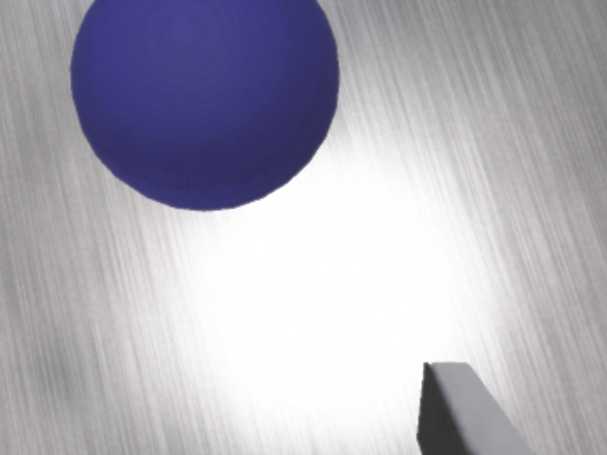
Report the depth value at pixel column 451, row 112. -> ~0.144 m
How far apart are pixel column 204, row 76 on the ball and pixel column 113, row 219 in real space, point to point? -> ~0.047 m
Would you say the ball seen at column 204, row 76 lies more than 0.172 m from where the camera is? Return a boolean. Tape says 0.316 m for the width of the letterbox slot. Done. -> False
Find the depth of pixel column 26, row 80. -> ~0.148 m
